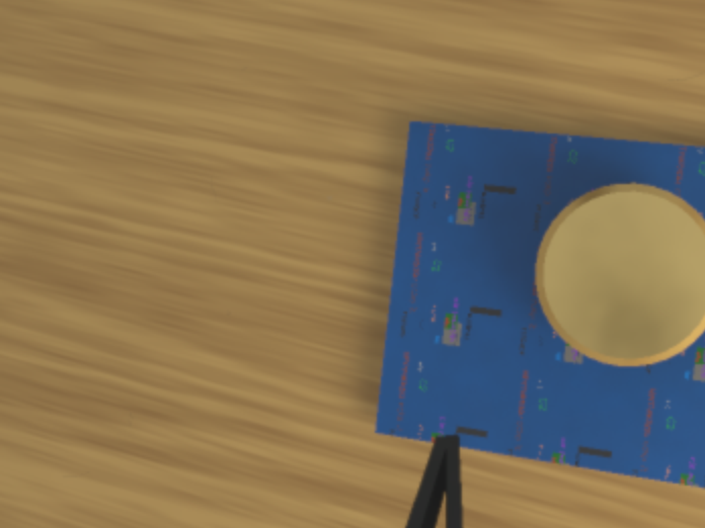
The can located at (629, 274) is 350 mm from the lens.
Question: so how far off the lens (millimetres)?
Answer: 350

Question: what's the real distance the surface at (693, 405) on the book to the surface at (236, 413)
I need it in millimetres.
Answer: 250

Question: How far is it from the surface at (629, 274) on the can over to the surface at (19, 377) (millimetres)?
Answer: 367

